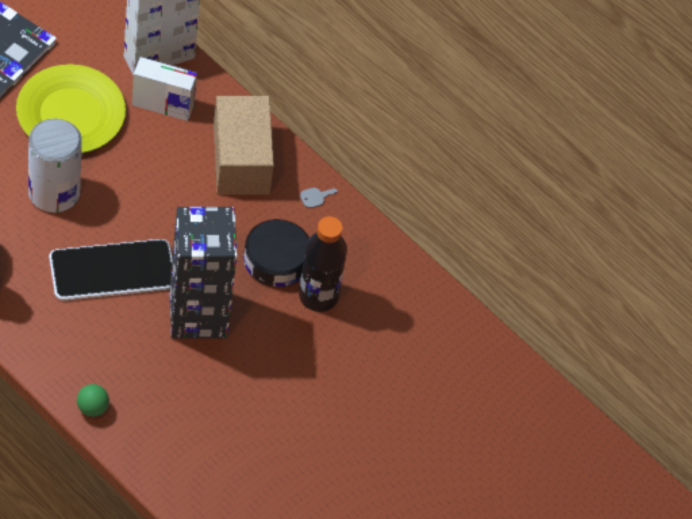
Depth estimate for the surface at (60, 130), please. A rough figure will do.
Around 13 feet.
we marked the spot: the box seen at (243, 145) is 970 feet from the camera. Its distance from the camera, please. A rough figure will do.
970 feet can't be right. It looks like about 13 feet.
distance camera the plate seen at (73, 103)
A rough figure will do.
Roughly 13 feet.
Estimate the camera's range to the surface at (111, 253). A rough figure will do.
That's 13 feet.
